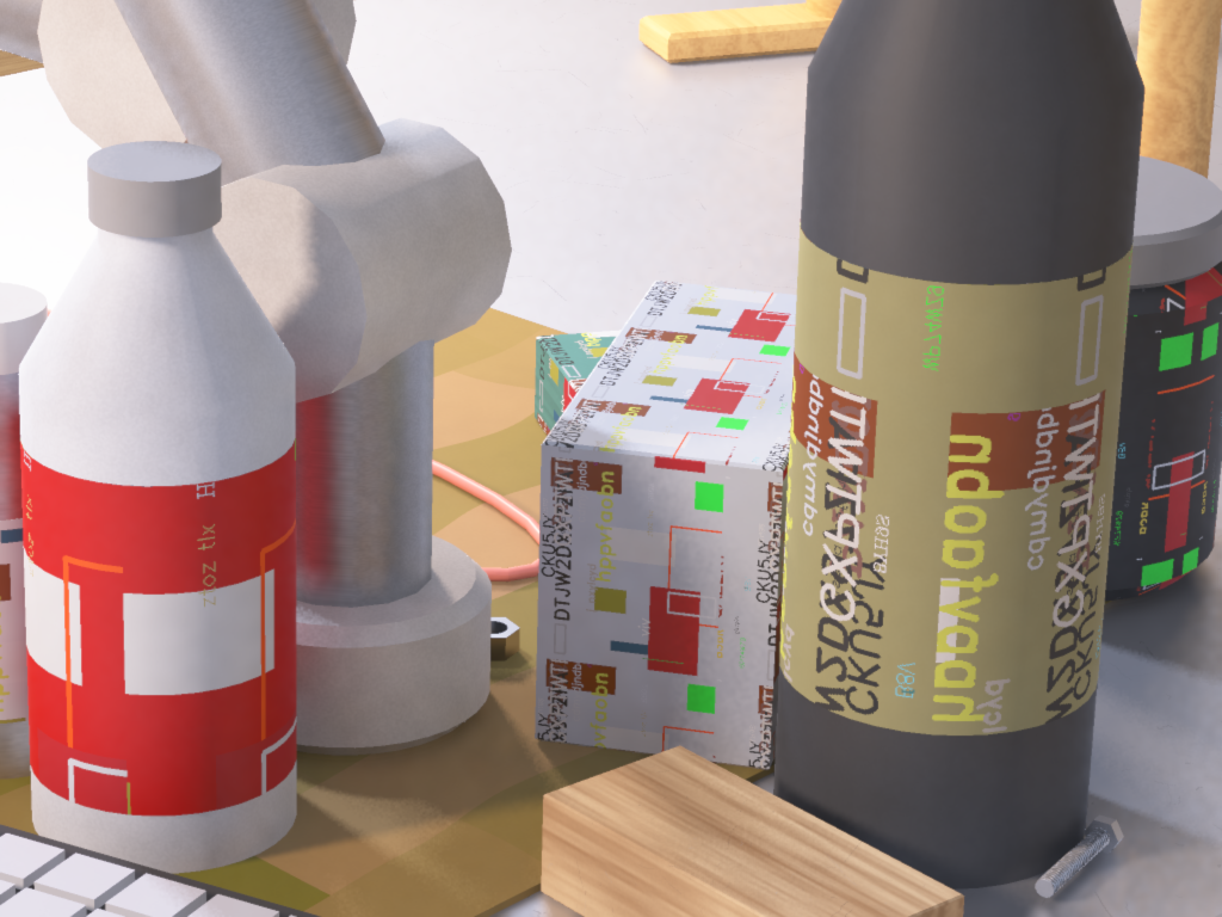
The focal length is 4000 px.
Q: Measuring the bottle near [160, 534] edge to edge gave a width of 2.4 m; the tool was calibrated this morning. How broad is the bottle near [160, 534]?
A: It looks closer to 2.4 inches, so I'd double-check that 2.4 m.
